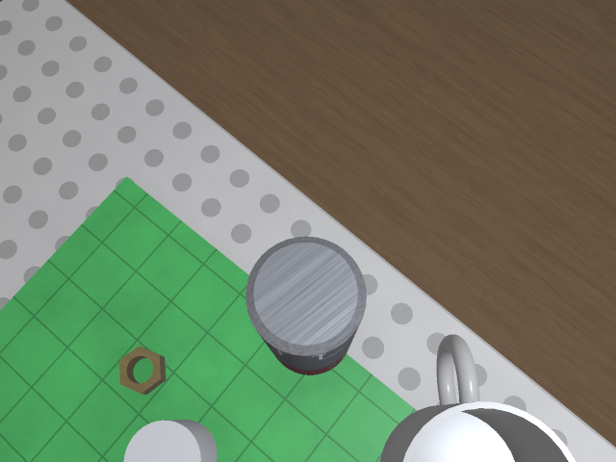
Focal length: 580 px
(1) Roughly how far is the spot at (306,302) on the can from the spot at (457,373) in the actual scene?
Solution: 9.9 centimeters
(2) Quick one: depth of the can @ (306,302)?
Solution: 25.1 centimeters
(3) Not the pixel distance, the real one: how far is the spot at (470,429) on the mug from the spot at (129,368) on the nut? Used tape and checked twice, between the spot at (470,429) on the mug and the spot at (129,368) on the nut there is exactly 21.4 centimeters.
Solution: 21.4 centimeters
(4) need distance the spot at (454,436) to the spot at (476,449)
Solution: 1.5 centimeters
